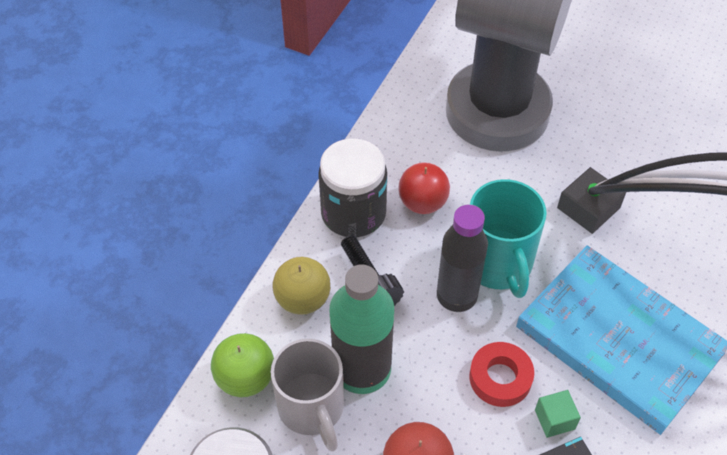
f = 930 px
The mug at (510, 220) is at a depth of 1066 mm.
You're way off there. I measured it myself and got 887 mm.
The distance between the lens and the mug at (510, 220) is 887 mm.
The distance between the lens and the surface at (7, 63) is 1813 mm.
